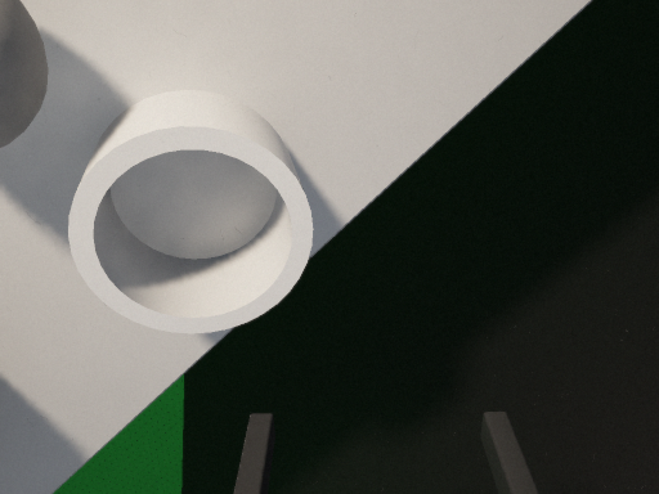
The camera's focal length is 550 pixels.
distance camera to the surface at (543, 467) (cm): 47.5
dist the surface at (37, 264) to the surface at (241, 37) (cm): 14.2
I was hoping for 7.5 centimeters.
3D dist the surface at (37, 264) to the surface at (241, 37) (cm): 14.2
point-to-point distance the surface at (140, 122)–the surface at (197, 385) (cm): 83.6
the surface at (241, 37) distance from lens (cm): 22.7
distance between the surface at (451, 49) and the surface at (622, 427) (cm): 36.4
